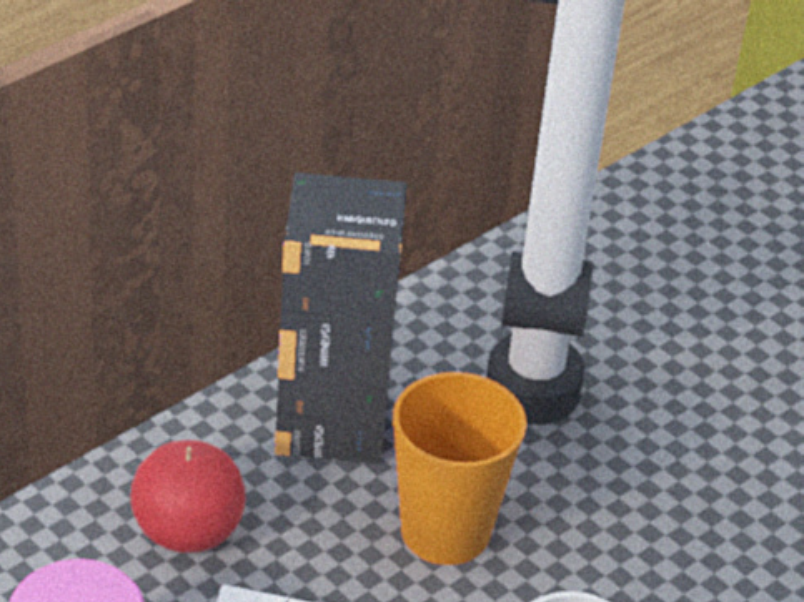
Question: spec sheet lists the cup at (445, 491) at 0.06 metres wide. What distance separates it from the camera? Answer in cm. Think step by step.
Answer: Real size = 6.0 cm (given)
Edges: (396, 450), (507, 485)
Apparent size = sqrt((507 - 396)^2 + (485 - 450)^2) = 116 px
Focal length ≈ 2360 px
Depth = focal length * real size / apparent size = 2360 * 6.0 / 116 = 122.1 cm
